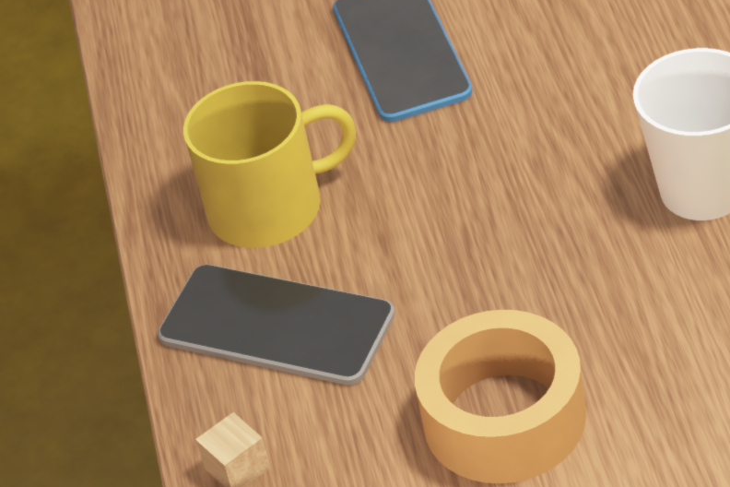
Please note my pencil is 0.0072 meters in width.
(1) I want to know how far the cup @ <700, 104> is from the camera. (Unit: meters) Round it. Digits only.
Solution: 1.6
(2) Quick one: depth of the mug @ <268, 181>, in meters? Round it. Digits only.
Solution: 1.6
